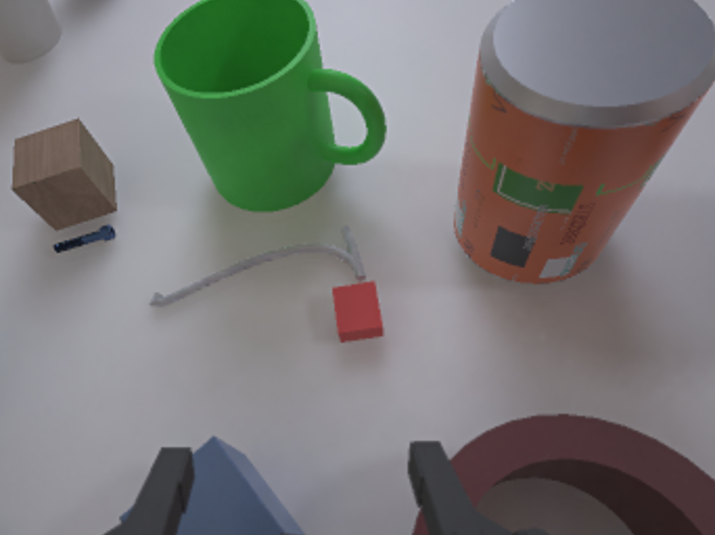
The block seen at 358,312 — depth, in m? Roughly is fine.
Roughly 0.24 meters.

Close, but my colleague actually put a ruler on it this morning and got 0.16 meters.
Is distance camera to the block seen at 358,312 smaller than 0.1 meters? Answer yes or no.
No.

